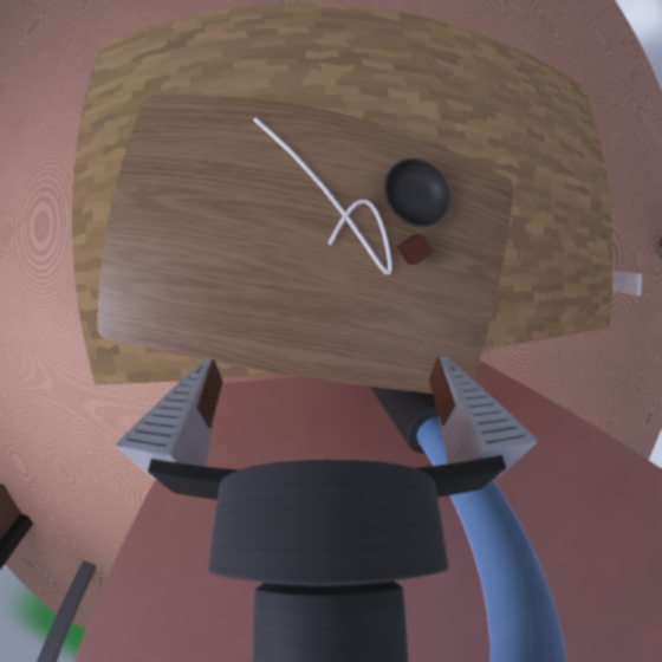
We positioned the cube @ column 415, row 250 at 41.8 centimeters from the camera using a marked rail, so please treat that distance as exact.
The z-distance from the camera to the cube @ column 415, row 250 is 41.8 centimeters.
